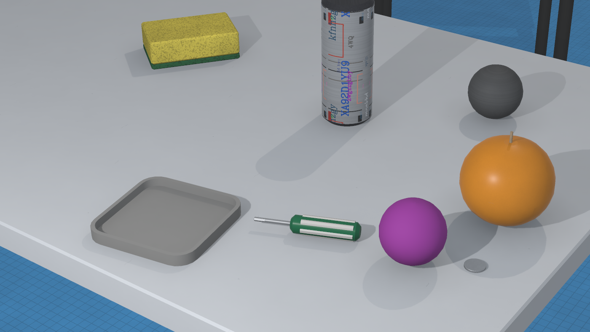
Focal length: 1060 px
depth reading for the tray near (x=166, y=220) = 94.8cm
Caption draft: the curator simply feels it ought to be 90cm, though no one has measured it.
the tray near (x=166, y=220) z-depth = 94.8cm
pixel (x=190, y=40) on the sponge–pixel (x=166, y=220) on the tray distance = 34cm
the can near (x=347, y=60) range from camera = 106.1cm
